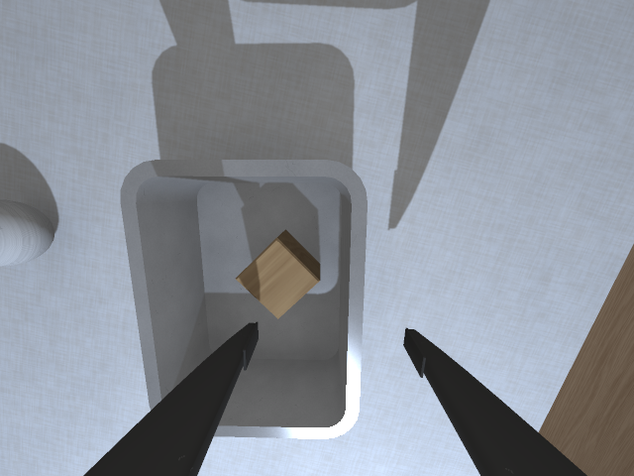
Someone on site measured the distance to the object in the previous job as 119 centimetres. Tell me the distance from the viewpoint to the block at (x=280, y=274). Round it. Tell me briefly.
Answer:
Maybe 14 centimetres.
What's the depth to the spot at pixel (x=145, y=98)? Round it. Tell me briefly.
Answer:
Depth: 16 centimetres.
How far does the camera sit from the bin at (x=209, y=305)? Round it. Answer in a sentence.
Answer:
It's about 18 centimetres away.
